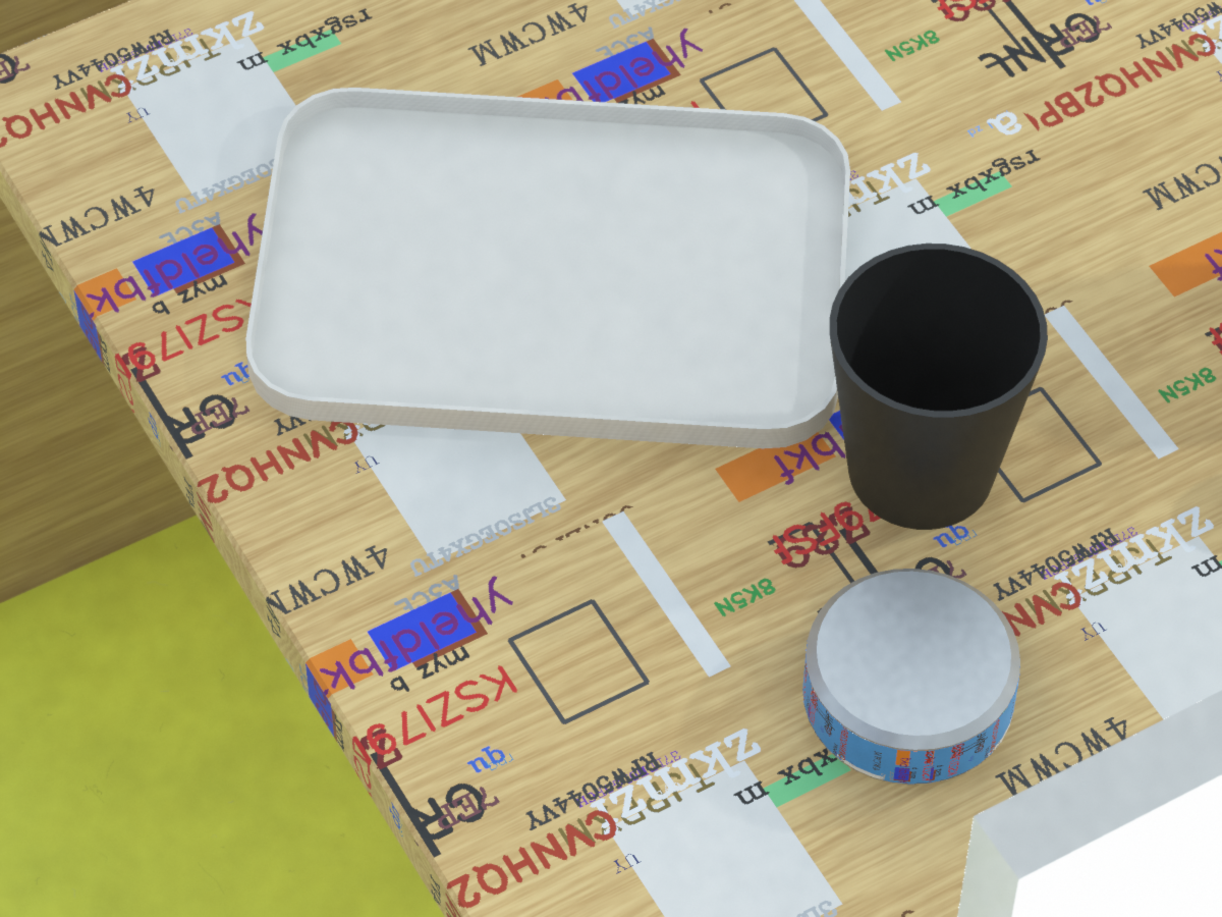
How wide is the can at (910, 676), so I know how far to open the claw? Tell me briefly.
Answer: Maybe 0.3 ft.
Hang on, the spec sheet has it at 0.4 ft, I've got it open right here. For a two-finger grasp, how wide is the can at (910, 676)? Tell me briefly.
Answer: 0.4 ft
